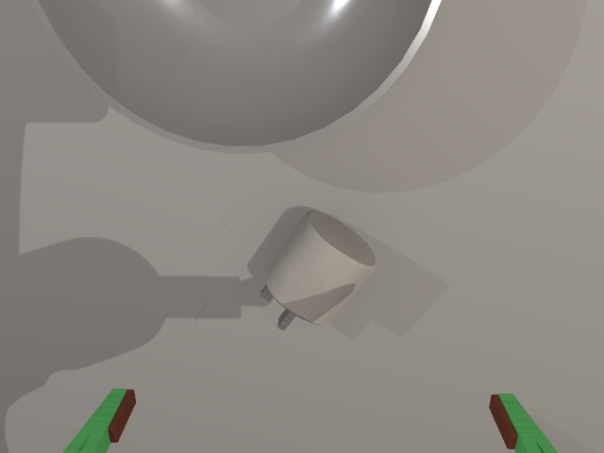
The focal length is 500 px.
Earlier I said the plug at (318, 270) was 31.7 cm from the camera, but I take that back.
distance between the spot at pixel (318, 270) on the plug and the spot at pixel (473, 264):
9.5 cm.
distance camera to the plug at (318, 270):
22.9 cm.
